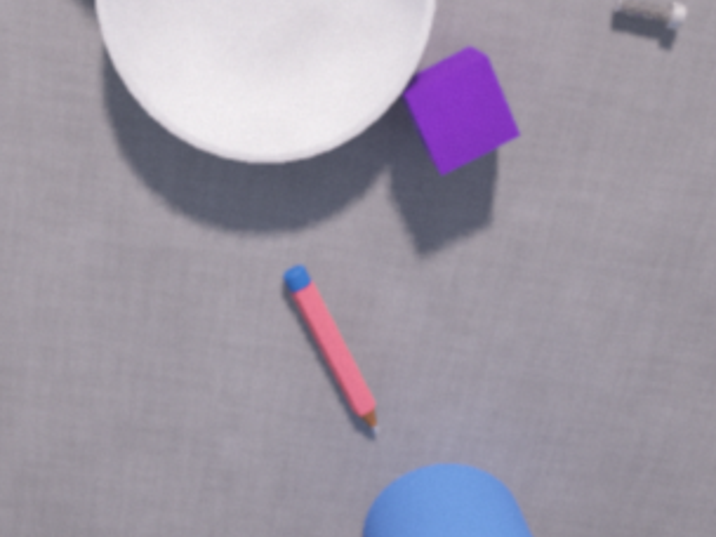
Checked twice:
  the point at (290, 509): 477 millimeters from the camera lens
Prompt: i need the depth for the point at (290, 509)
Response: 477 millimeters.

